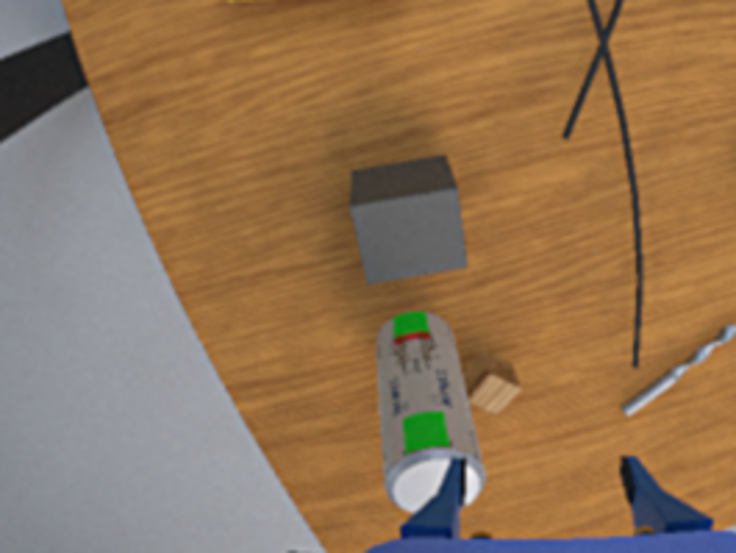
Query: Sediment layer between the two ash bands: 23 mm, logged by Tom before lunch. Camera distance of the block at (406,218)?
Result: 323 mm
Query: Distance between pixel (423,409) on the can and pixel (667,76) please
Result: 244 mm
